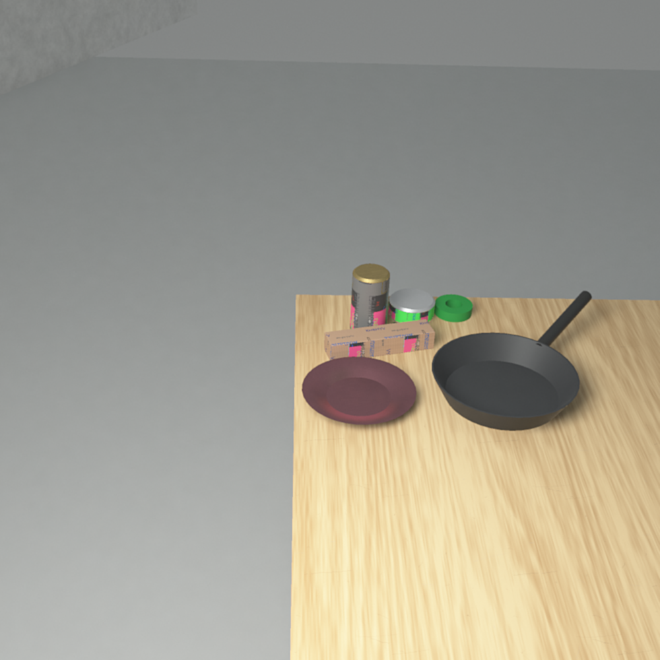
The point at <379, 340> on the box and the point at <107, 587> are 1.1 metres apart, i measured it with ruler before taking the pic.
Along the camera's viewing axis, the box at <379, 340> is 1.7 metres out.
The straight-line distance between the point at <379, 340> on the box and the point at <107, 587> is 1.1 metres.
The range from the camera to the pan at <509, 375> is 1.6 metres.
